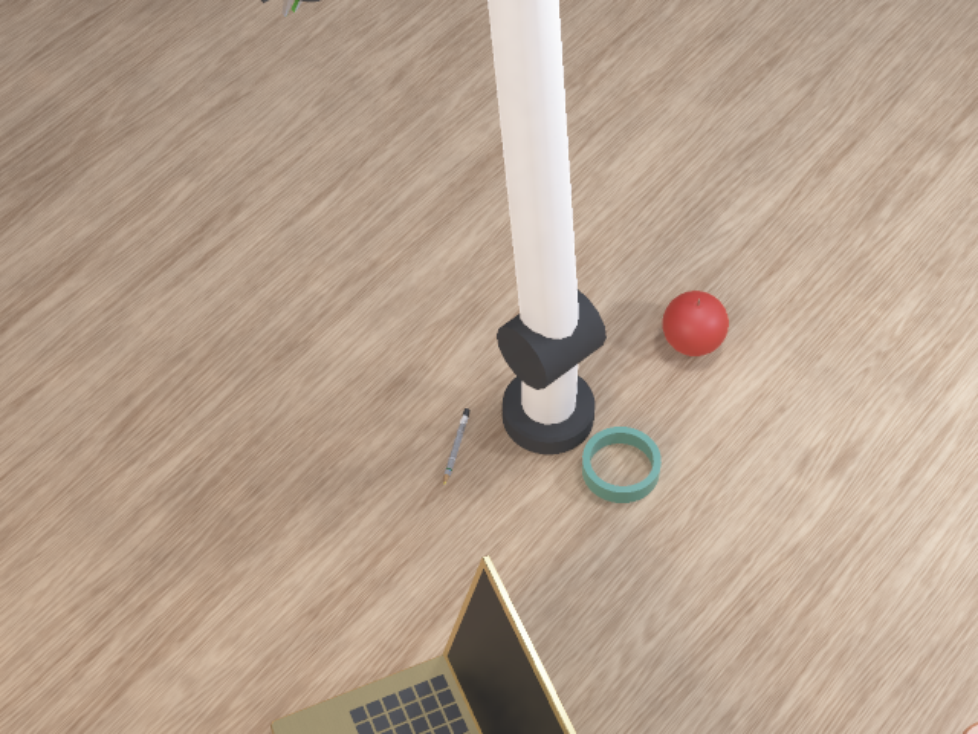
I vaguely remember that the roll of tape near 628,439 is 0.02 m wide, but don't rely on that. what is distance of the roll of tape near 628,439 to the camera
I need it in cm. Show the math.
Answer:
Physical size ≈ 9.2 cm
Edge pixels: (582, 464), (659, 464)
Apparent size = 659 − 582 = 77 px
Focal length ≈ 1690 px
Distance = focal length × physical size ÷ apparent size = 1690 × 9.2 ÷ 77 = 201.9 cm
